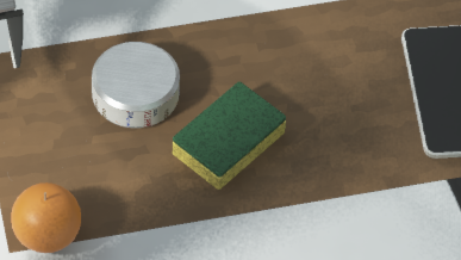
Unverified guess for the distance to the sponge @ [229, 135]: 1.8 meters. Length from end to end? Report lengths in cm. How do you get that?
Distance ≈ 205.8 cm
Edge pixels: (191, 167), (266, 101)
Size in the image = √((266 - 191)² + (167 - 101)²) = 100 px
Focal length ≈ 2160 px
Actual size = distance × size in the image / focal length = 205.8 × 100 / 2160 = 9.5 cm
